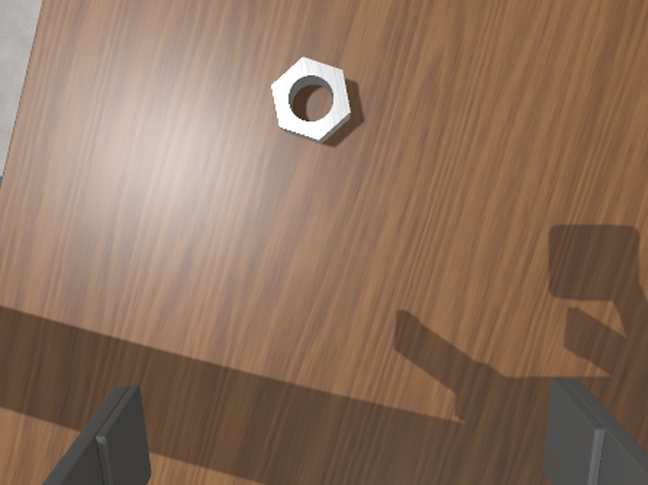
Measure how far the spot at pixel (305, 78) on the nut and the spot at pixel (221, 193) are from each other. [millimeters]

~81 mm

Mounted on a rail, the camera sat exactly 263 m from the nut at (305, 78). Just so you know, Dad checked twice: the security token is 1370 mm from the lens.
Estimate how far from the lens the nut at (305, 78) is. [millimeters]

That 263 m doesn't fit this picture. I'd estimate 263 mm.

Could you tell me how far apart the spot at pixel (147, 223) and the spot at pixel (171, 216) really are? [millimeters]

16 mm or so.

